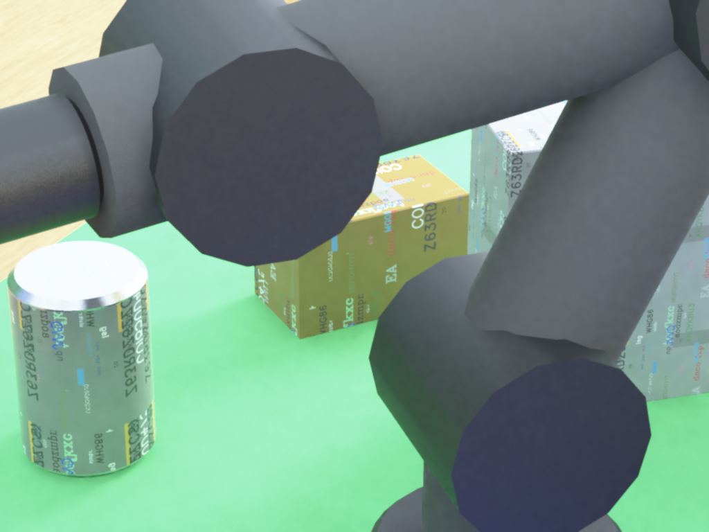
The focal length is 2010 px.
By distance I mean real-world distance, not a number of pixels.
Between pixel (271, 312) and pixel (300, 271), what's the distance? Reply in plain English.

Estimated: 2.4 in.

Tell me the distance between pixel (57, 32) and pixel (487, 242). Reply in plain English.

I get 119.6 in.

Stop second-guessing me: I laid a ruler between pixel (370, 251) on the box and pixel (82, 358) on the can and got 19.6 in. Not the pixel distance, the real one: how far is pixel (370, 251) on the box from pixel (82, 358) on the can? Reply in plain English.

I'll go with the given 19.6 in.

